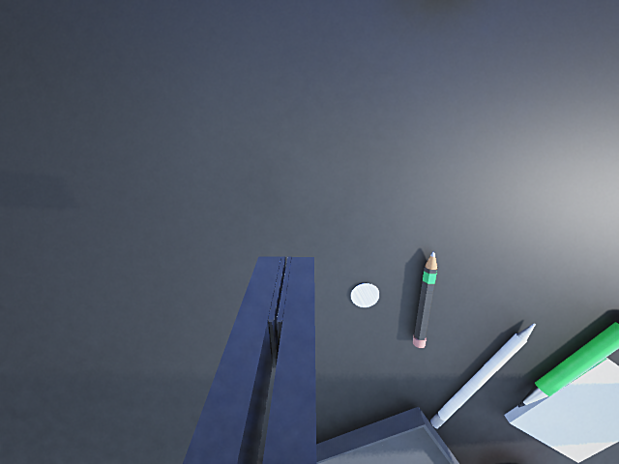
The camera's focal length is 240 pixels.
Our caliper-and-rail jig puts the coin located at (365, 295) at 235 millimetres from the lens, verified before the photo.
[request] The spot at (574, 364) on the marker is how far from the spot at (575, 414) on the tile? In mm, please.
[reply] Straight line: 80 millimetres.
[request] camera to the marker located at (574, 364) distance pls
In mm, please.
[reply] The depth is 243 millimetres.
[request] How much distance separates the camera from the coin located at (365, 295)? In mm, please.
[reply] That's 235 millimetres.
